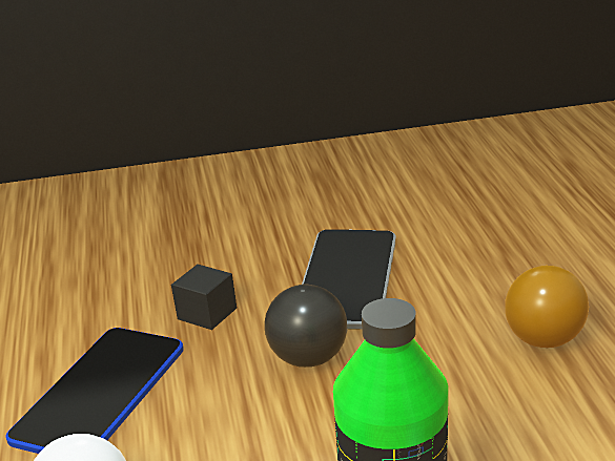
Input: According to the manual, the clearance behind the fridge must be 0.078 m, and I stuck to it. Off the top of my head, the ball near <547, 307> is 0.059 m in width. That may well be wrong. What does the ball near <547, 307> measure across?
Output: That'd be about 0.064 m.
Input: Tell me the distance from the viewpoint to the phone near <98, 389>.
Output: 0.751 m or so.
